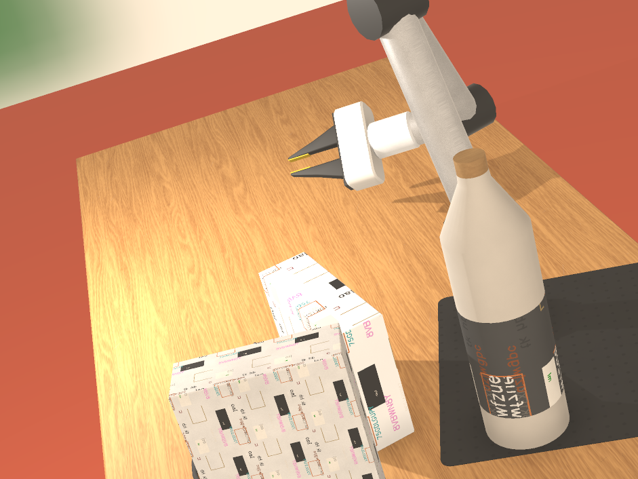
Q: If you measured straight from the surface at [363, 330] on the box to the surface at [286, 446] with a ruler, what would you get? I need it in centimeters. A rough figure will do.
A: Measured point to point, the surface at [363, 330] on the box and the surface at [286, 446] are 15 cm apart.
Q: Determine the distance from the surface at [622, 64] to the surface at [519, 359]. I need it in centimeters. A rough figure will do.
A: The Euclidean distance from the surface at [622, 64] to the surface at [519, 359] measures 316 cm.
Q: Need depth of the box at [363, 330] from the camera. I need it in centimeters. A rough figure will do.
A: The depth of the box at [363, 330] is 115 cm.
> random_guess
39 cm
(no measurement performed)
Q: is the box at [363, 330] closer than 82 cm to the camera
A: Nope.
